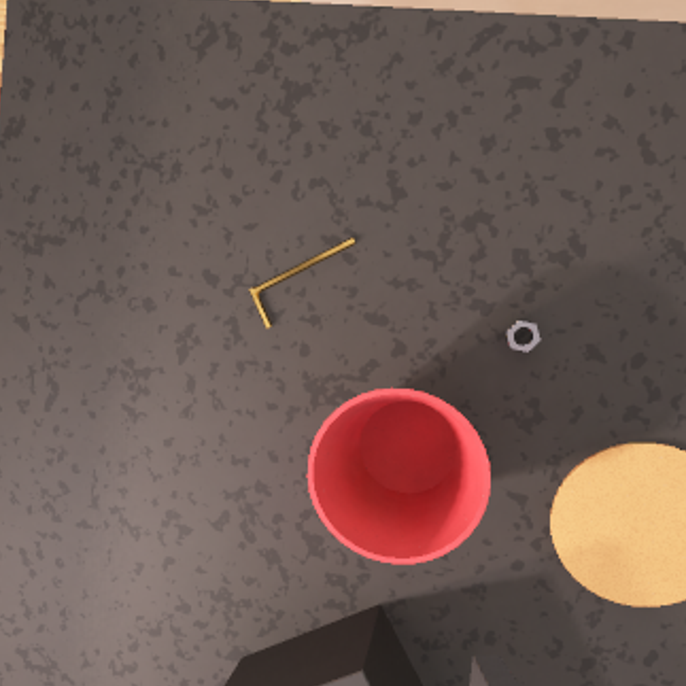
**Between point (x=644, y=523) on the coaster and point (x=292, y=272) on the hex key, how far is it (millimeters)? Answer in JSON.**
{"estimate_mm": 247}

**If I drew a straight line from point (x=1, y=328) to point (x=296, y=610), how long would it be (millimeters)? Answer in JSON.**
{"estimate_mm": 284}

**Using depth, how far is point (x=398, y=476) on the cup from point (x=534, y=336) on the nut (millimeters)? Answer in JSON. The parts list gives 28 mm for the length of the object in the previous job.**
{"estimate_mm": 113}

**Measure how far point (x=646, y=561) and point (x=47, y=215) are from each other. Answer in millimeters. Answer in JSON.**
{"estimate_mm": 428}

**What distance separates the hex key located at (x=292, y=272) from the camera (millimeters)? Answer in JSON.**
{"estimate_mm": 430}

